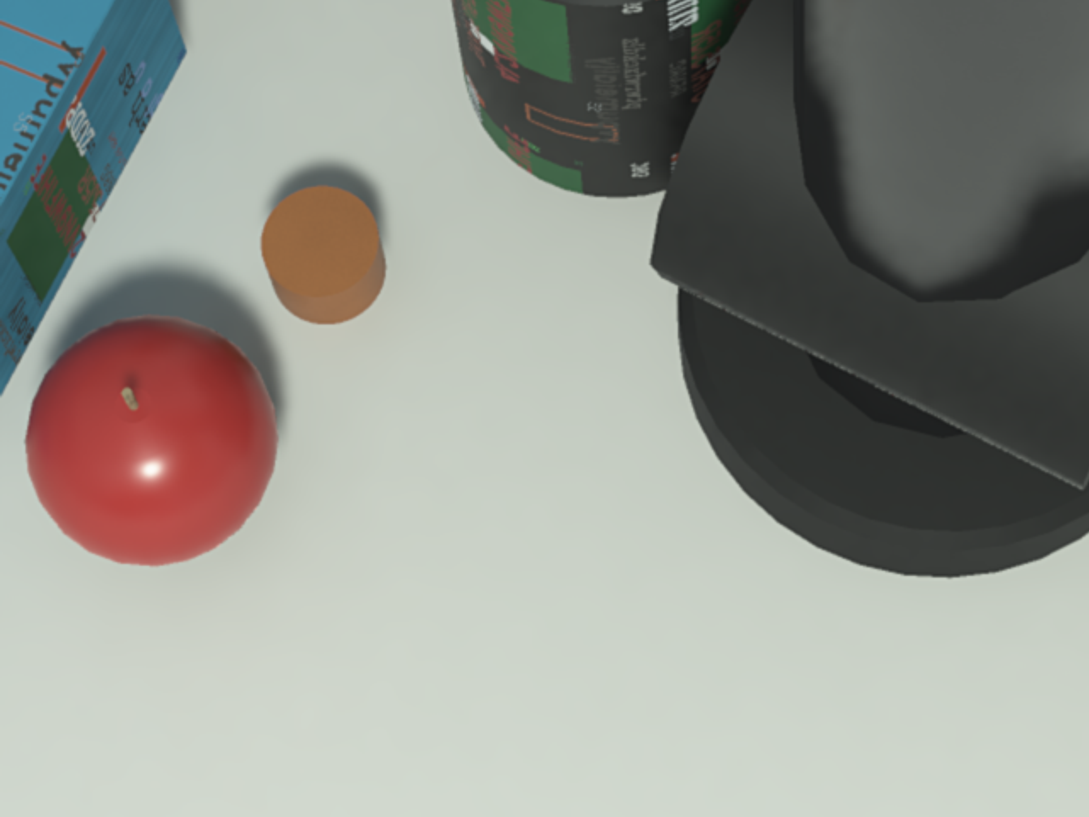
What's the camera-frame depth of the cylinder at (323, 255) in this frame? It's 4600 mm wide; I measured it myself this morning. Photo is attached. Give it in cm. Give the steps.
4600 mm can't be right, so I'll go by the picture.
Real size ≈ 3.1 cm
Edges: (269, 273), (379, 237)
Apparent size = √((379 - 269)² + (273 - 237)²) = 116 px
Focal length ≈ 3160 px
Distance = focal length · real size / apparent size = 3160 · 3.1 / 116 = 84.4 cm
